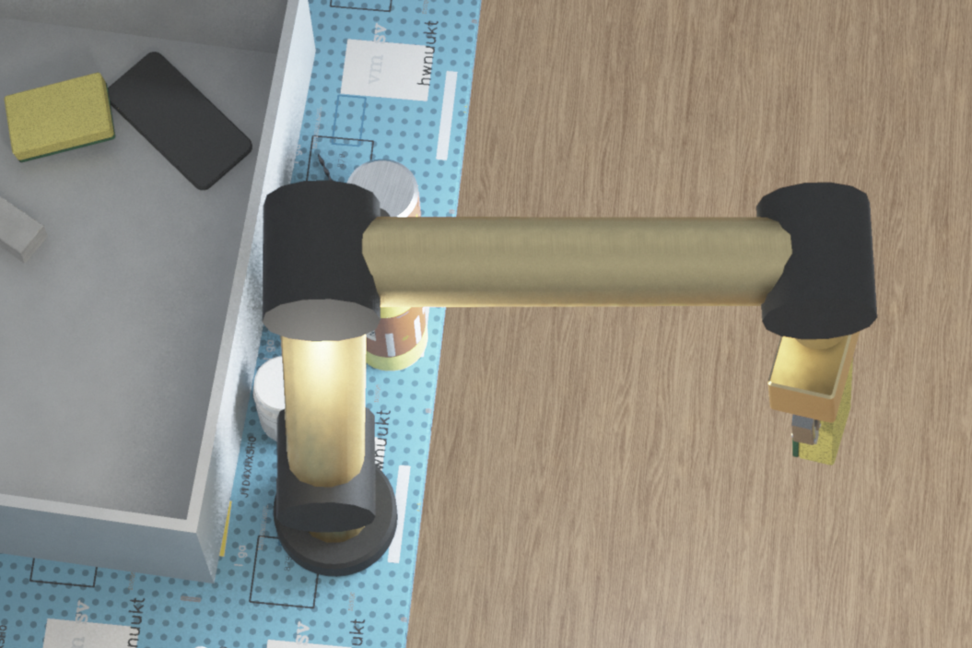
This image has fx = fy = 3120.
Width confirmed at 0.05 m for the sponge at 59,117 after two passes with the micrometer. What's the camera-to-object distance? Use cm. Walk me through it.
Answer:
Actual size ≈ 5.0 cm (your figure)
Endpoints: (51, 84), (67, 150)
Size in the image = √((67 − 51)² + (150 − 84)²) = 68 px
Distance from the camera = focal length × actual size ÷ size in the image = 3120 × 5.0 ÷ 68 = 229.4 cm
